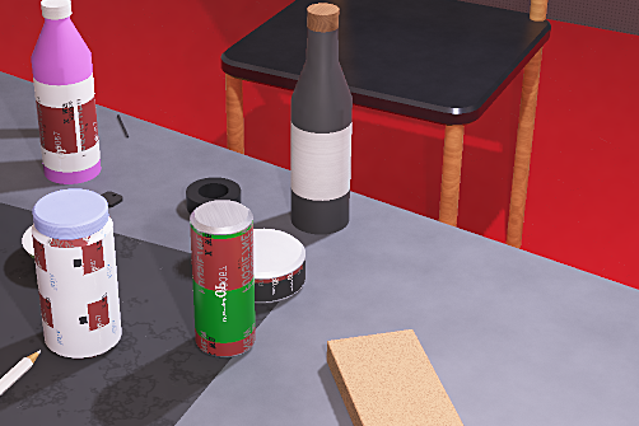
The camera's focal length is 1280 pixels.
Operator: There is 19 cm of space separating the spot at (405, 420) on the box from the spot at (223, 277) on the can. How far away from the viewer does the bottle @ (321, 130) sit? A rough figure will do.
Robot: About 122 cm.
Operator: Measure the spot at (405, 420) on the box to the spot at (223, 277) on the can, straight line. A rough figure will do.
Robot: 19 cm.
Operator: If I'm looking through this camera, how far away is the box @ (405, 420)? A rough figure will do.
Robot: About 100 cm.
